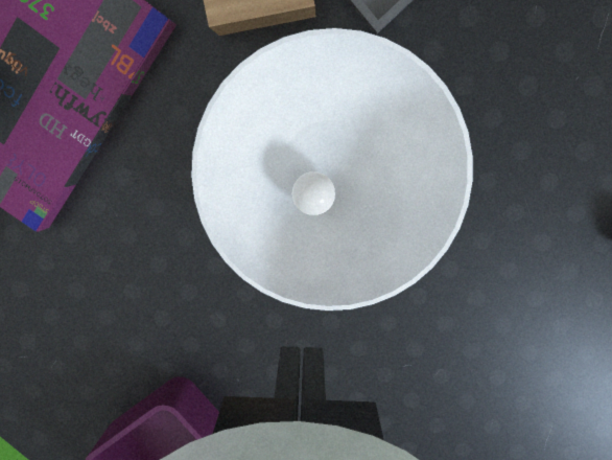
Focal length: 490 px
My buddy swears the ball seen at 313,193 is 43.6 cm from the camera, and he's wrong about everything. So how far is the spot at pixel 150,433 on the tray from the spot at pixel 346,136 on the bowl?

29.6 cm

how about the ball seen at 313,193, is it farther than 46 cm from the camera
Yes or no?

No

